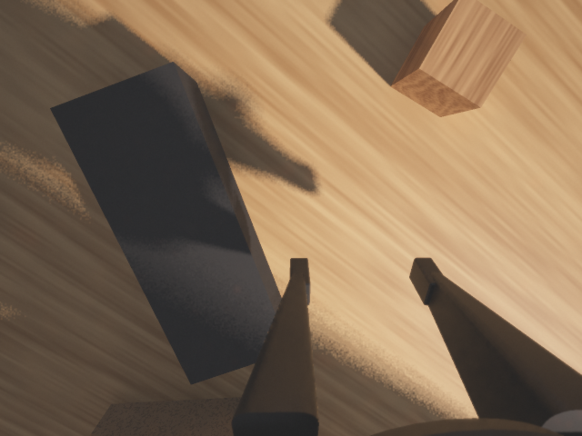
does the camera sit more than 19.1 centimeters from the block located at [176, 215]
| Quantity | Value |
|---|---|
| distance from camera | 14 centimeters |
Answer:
No
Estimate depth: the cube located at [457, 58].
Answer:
13.1 centimeters
